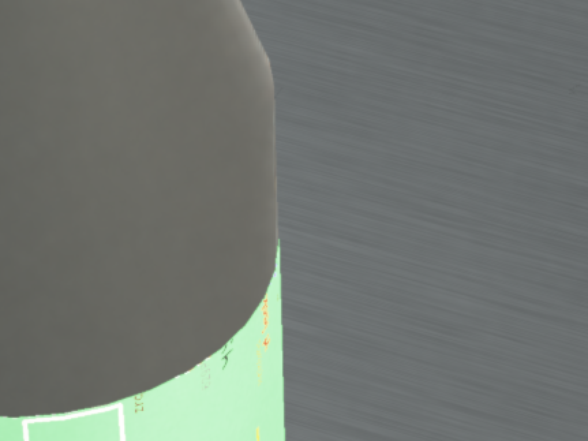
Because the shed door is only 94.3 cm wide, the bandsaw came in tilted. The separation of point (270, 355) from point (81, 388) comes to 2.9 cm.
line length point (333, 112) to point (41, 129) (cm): 22.9
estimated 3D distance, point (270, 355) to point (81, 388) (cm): 2.9
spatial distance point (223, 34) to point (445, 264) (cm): 18.7
